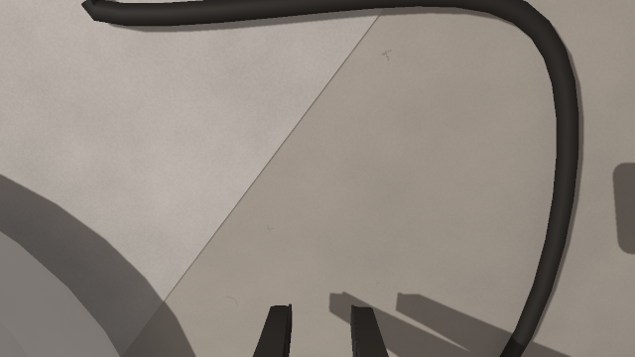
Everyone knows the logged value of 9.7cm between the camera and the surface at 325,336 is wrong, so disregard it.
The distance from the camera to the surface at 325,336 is 18.5cm.
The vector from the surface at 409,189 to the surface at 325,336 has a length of 7.6cm.
